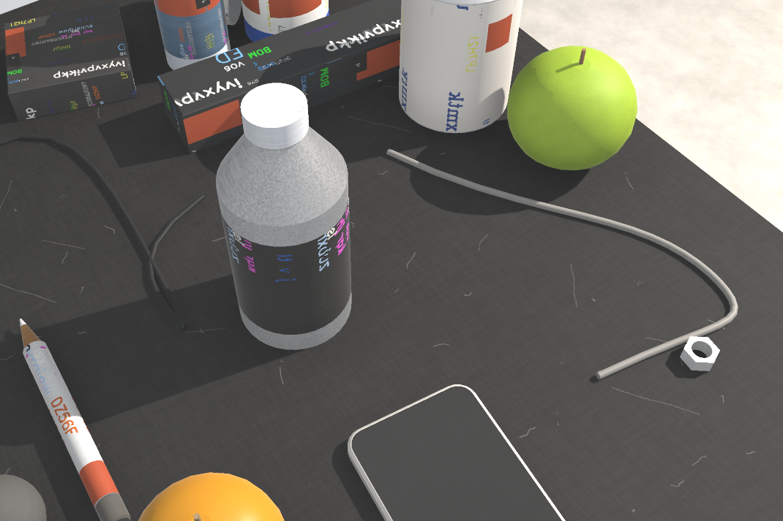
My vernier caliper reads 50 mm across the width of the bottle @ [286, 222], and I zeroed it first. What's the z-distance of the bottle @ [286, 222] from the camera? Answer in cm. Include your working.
Physical span ≈ 5.0 cm (from the question)
Endpoints: (221, 218), (348, 213)
Span in the image = √((348 - 221)² + (218 - 213)²) = 127 px
Focal length ≈ 910 px
Distance from the camera = focal length × physical span / span in the image = 910 × 5.0 / 127 = 35.8 cm
